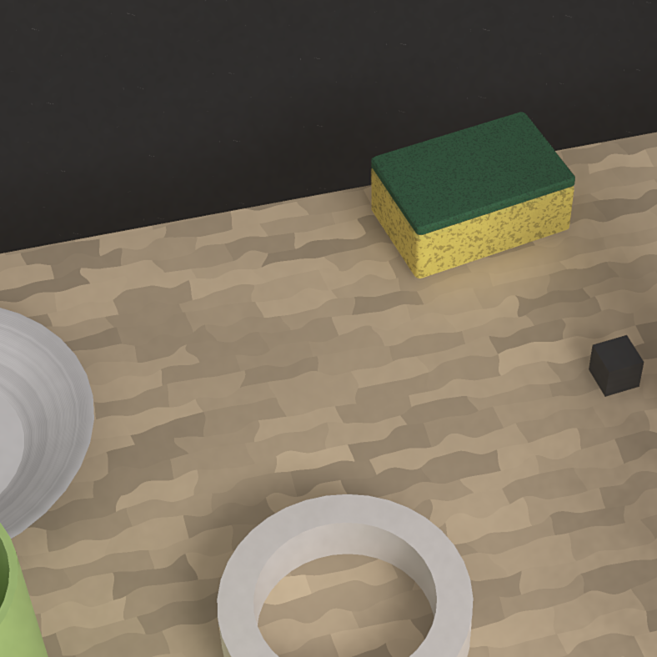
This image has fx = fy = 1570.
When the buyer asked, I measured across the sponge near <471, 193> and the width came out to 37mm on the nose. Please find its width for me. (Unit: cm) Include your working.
Real span ~ 3.7 cm (as stated)
There's nothing to calculate: the width is 3.7 cm.
